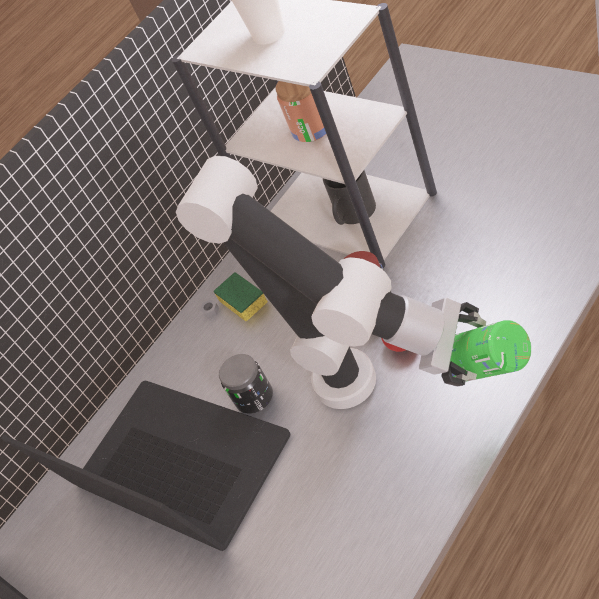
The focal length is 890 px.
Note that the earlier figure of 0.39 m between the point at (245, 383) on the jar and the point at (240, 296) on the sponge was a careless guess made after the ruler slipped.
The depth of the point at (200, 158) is 2.1 m.
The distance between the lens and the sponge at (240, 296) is 1.8 m.
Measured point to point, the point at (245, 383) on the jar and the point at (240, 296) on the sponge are 0.27 m apart.
